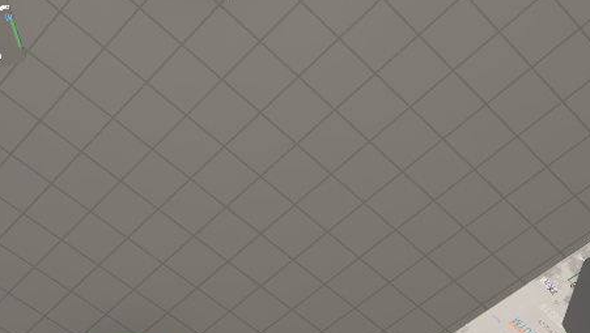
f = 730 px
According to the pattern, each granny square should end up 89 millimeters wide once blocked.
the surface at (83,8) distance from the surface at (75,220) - 124 millimeters
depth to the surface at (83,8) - 347 millimeters
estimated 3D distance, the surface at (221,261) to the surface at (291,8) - 156 millimeters
